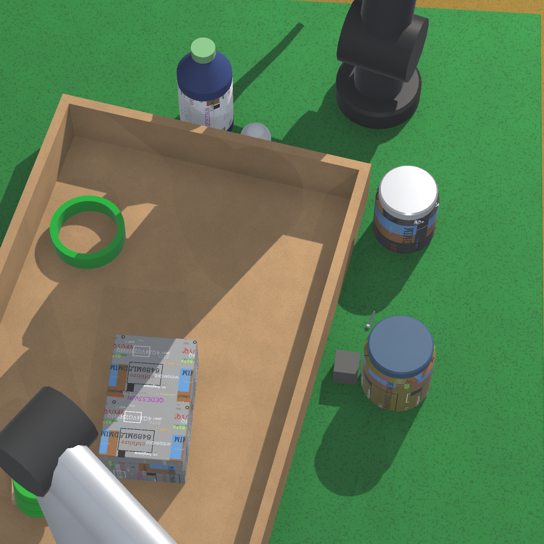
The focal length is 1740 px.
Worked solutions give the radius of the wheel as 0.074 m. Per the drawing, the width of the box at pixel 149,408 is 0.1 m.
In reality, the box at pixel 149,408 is 0.1 m wide.
